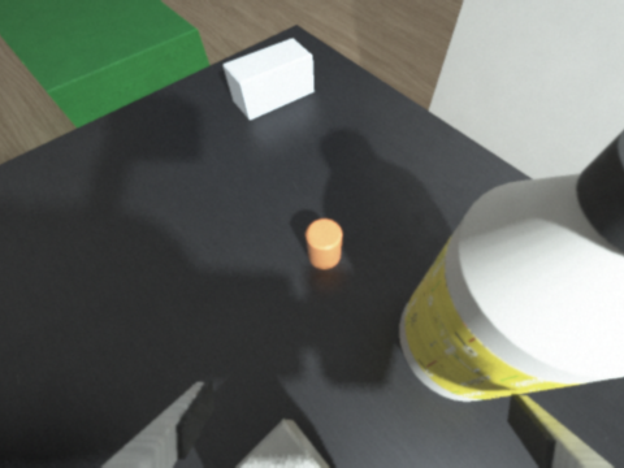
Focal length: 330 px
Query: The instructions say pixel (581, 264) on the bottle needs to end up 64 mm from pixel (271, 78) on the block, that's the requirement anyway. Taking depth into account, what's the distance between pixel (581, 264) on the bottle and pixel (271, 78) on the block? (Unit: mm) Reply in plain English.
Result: Around 235 mm.
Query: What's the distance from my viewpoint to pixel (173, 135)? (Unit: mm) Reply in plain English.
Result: Roughly 262 mm from the viewpoint.
